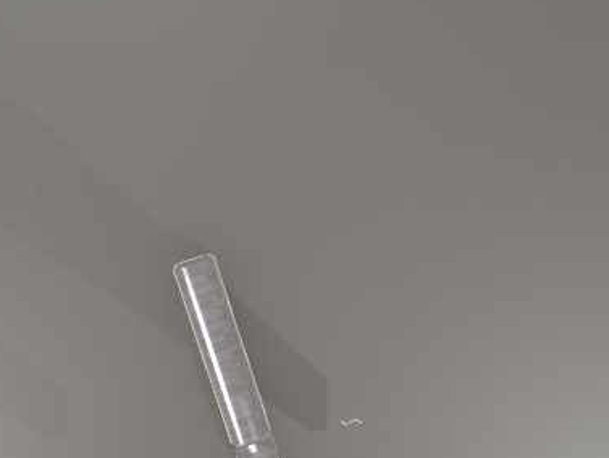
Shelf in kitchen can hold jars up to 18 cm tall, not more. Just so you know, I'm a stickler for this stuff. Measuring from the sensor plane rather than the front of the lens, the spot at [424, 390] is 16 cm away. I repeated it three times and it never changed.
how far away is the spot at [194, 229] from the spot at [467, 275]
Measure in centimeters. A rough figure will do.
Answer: 6
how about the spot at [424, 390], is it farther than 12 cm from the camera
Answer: yes
